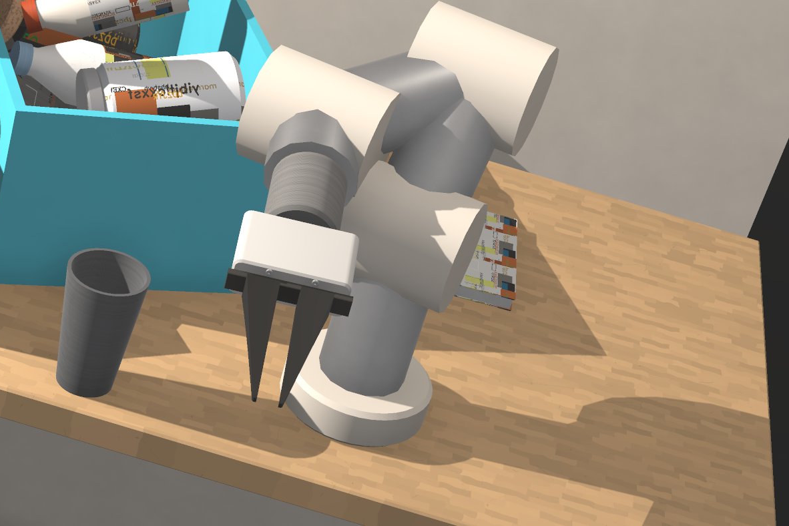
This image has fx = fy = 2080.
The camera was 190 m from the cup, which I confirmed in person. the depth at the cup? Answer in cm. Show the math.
190 m can't be right, so I'll go by the picture.
Actual size ~ 5.6 cm
Endpoints: (63, 310), (130, 335)
Size in pixels = sqrt((130 - 63)**2 + (335 - 310)**2) = 72 px
Distance from the camera = focal length * actual size / size in pixels = 2080 * 5.6 / 72 = 161.8 cm
